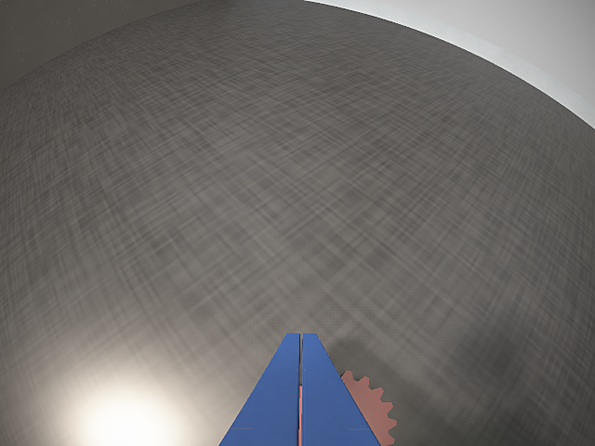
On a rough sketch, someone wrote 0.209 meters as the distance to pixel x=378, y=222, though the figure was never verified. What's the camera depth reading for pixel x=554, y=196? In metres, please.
0.211
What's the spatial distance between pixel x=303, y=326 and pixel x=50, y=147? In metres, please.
0.342
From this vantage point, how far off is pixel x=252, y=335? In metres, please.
0.143
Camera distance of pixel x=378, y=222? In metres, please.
0.189
